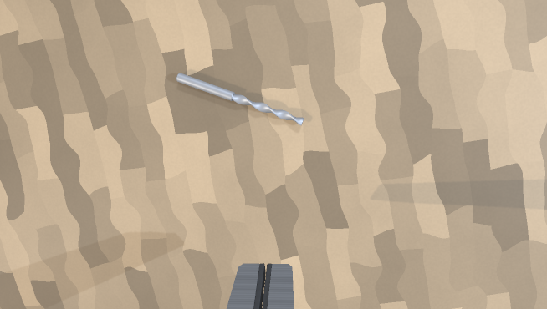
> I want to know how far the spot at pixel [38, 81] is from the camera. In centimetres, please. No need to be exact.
14
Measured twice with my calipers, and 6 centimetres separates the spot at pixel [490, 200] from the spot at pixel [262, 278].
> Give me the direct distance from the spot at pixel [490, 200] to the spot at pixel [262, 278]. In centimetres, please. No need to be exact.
6
